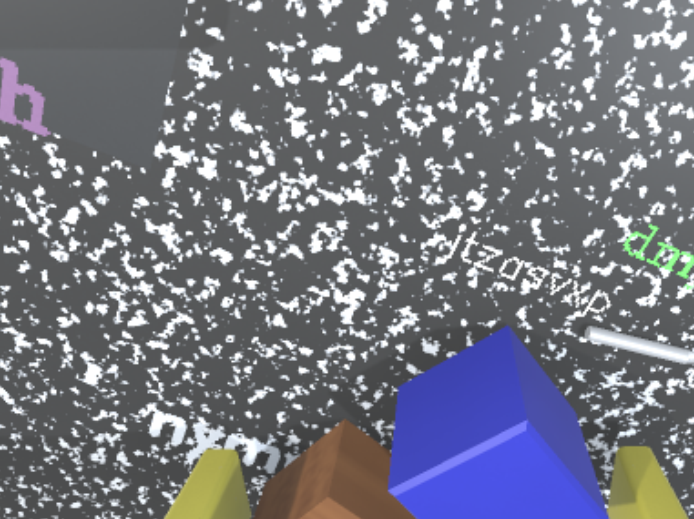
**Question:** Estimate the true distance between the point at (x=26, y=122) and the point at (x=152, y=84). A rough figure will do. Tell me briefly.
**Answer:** 3 centimeters

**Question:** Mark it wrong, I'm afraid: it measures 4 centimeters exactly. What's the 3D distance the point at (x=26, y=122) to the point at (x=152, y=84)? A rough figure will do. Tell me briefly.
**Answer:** I get 4 centimeters.

